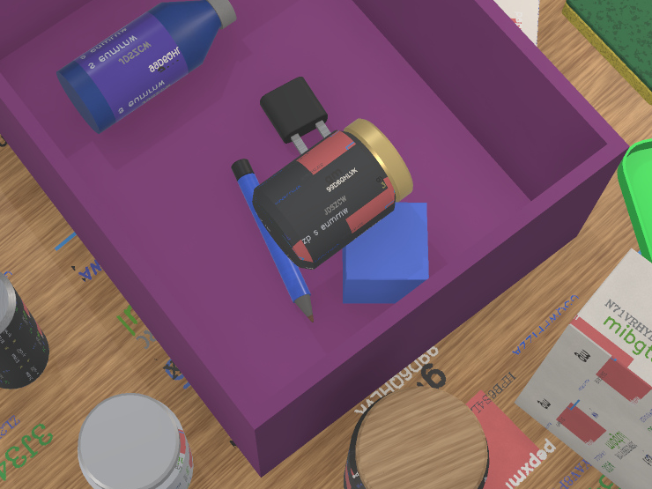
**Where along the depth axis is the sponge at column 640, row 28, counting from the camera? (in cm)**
105.7 cm.

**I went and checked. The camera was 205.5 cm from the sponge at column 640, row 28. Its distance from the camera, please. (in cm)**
205.5 cm.

